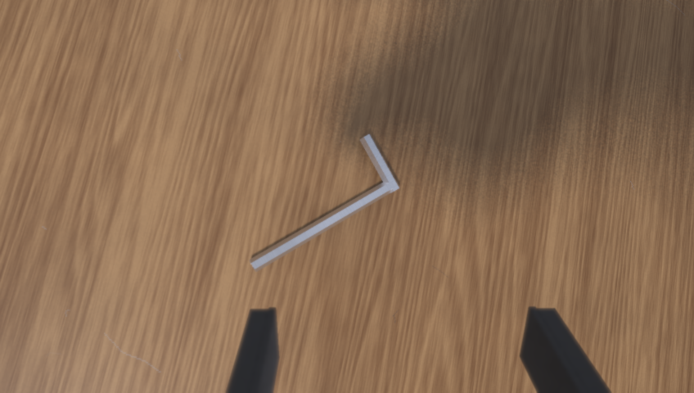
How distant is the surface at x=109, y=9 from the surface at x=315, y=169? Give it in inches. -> 3.5
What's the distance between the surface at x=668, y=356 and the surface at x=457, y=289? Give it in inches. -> 4.1
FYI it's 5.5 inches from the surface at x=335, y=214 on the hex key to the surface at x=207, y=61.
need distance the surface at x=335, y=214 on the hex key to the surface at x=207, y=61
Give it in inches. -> 5.5
